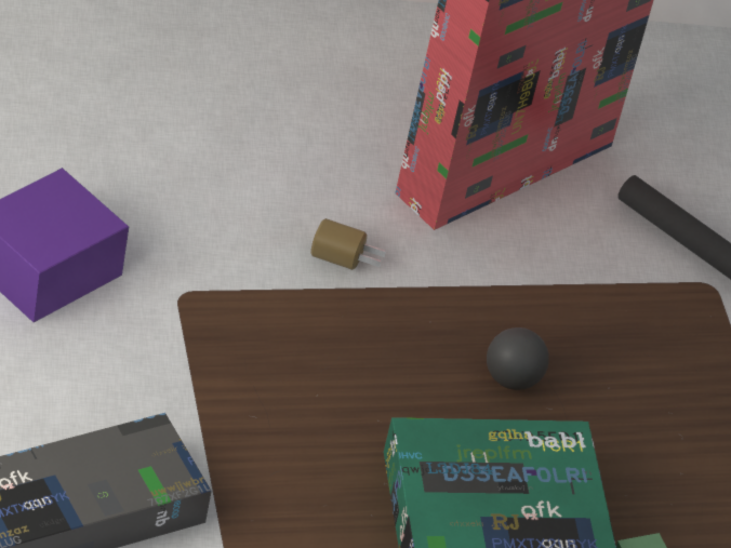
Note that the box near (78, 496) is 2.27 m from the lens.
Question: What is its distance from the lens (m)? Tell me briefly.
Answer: According to the information above, 2.27 m.

